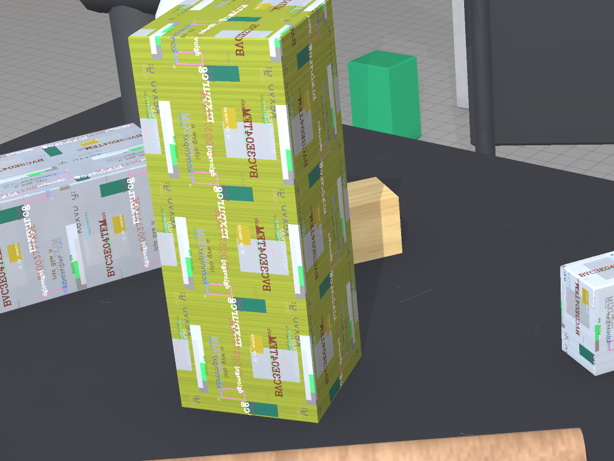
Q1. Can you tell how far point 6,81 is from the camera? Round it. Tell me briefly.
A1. Looks like 442 cm.

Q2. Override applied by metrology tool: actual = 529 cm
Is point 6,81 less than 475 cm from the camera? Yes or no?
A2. no

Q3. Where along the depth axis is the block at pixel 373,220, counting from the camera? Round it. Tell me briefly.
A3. That's 101 cm.

